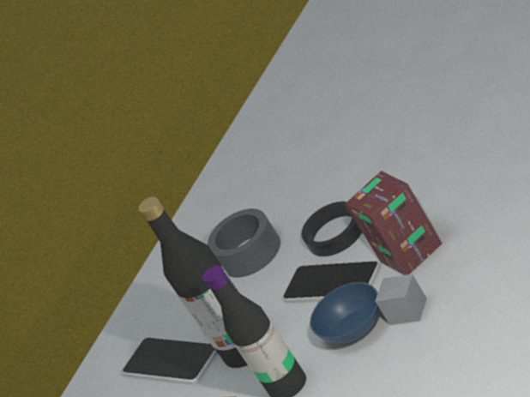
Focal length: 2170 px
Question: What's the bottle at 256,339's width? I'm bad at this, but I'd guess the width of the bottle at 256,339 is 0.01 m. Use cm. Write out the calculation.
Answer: Distance ≈ 300.3 cm
Edges: (234, 343), (269, 320)
Size in pixels = √((269 − 234)² + (343 − 320)²) = 42 px
True size = distance × size in pixels / focal length = 300.3 × 42 / 2170 = 5.8 cm
